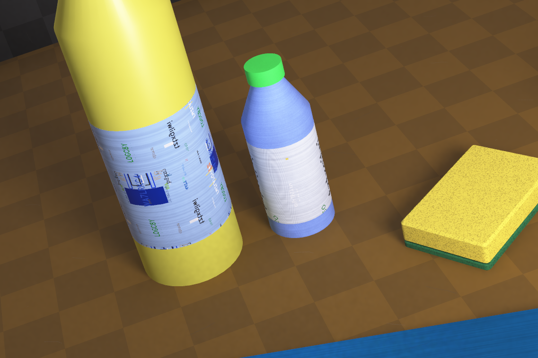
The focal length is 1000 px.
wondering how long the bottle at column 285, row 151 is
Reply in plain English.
About 6.3 in.
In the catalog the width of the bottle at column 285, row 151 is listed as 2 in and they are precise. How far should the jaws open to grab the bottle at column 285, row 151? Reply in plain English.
The answer is 2 in.
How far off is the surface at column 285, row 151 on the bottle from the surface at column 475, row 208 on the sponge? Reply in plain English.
I get 5.5 in.
